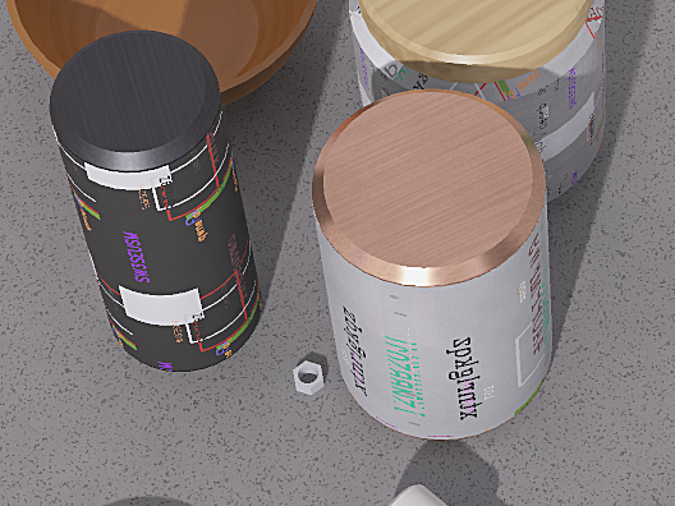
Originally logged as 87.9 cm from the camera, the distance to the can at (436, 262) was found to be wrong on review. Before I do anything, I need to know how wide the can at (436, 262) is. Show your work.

Depth: about 98.6 cm
Endpoints: (324, 271), (547, 258)
Size in the image = sqrt((547 - 324)^2 + (271 - 258)^2) = 223 px
Focal length: about 3090 px
Actual size = depth * size in the image / focal length = 98.6 * 223 / 3090 = 7.1 cm
